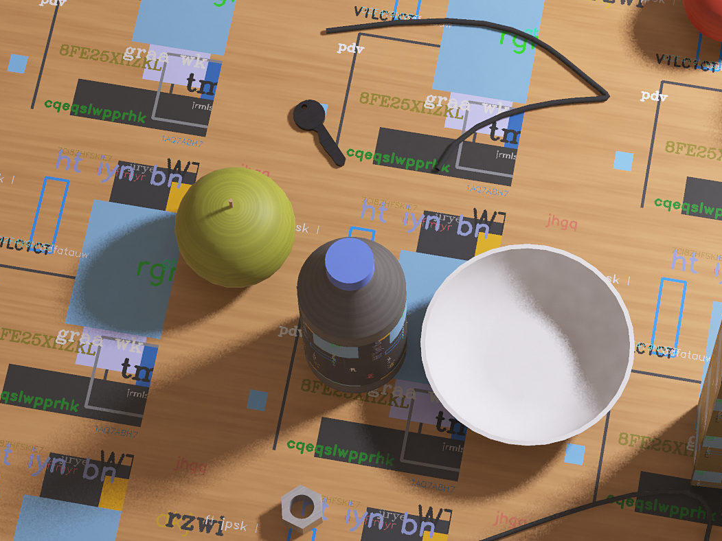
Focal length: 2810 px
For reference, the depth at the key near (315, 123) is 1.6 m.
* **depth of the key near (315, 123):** 1.6 m
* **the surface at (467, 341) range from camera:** 1.55 m
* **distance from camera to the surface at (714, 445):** 1.45 m
